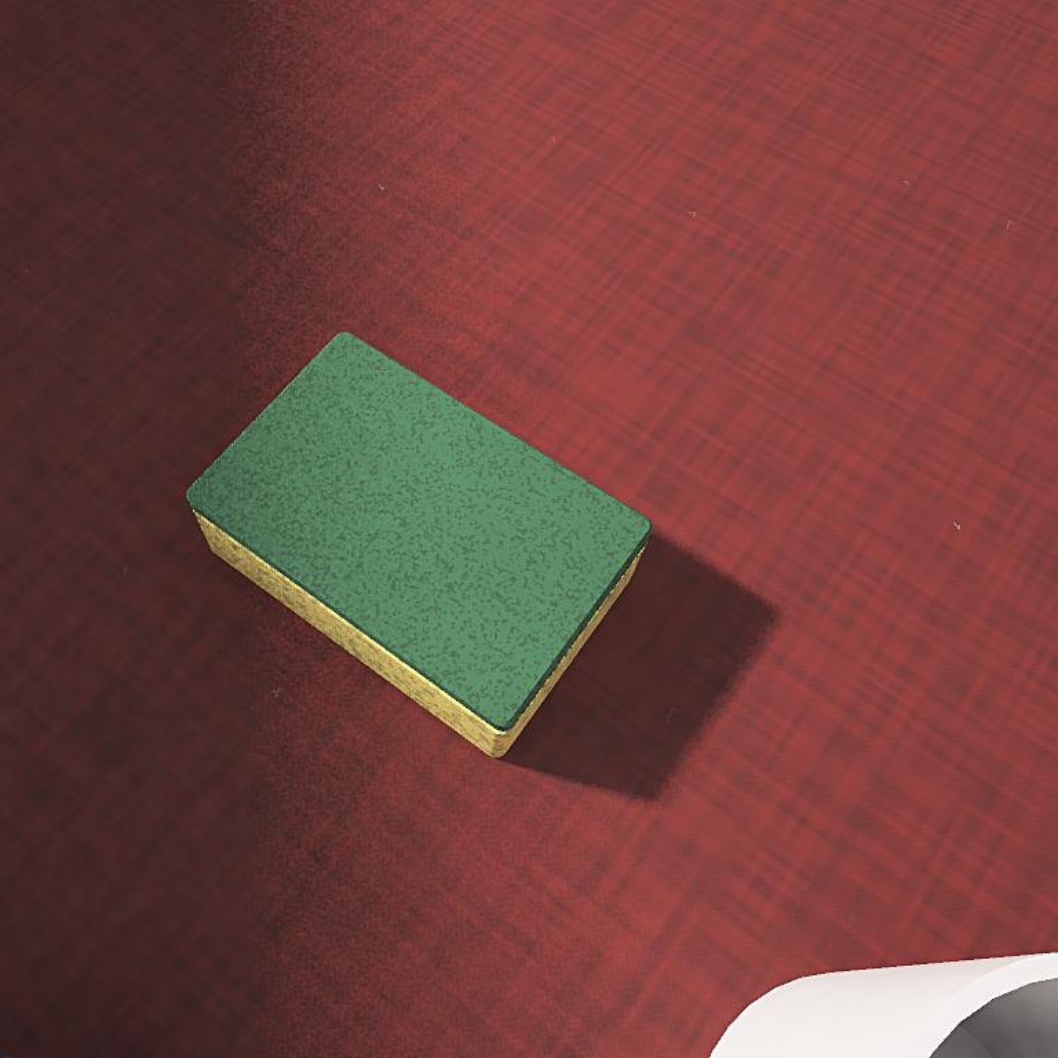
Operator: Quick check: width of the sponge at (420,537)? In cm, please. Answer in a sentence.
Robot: It's about 6.8 centimetres across.
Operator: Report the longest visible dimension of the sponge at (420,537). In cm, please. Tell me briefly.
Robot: Maybe 9.9 centimetres.
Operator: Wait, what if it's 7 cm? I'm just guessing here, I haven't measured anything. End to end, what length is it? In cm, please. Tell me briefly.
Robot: around 9.9 centimetres
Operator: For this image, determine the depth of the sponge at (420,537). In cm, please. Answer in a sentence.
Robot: It's about 23.7 centimetres away.
